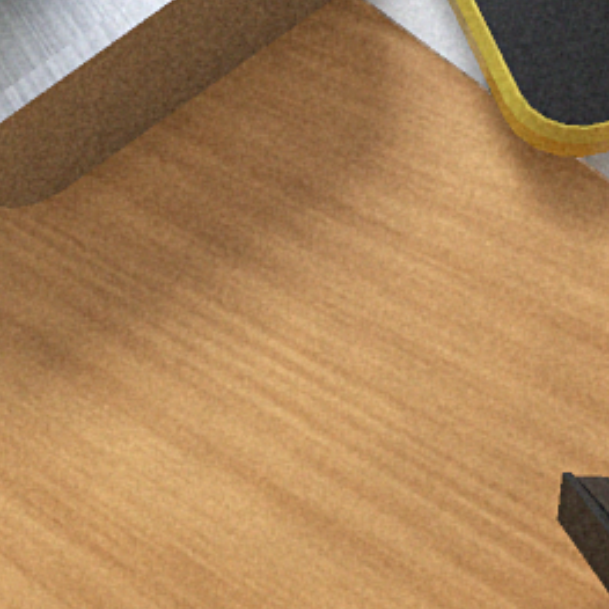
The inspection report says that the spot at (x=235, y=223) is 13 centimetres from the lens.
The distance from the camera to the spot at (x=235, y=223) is 13 centimetres.
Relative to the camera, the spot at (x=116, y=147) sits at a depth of 13 centimetres.
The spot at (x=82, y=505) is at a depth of 12 centimetres.
